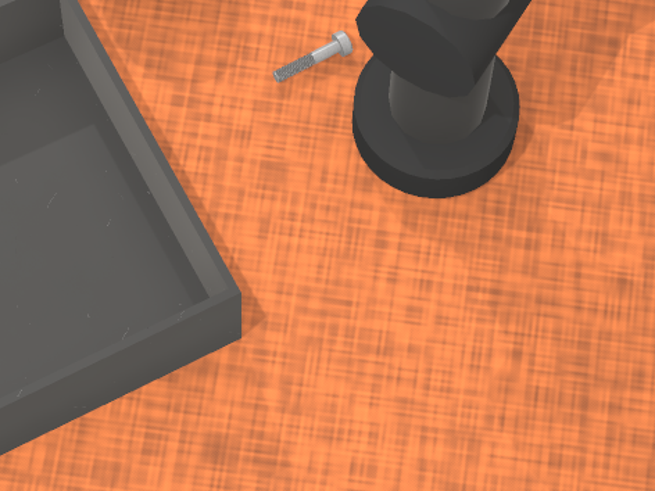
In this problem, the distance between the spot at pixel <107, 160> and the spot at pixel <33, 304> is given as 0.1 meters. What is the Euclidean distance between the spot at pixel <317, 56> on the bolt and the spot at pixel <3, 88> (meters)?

0.19

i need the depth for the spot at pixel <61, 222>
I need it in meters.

1.54

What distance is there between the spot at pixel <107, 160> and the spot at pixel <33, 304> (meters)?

0.1

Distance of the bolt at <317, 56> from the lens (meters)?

1.58

